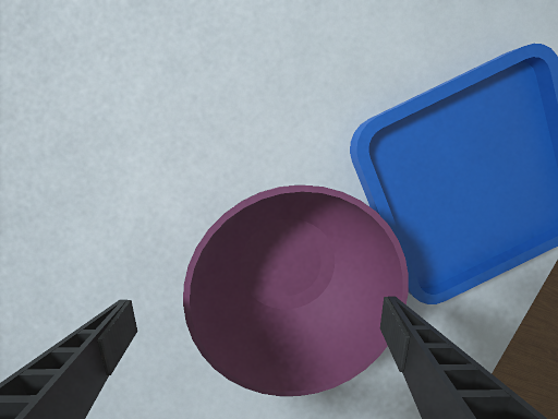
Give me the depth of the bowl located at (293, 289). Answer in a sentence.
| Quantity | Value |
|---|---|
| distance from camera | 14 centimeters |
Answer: Seen from the camera, the bowl located at (293, 289) lies at a depth of 14 centimeters.
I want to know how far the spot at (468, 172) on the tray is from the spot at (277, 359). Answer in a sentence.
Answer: Between the spot at (468, 172) on the tray and the spot at (277, 359), the distance is 11.9 centimeters.
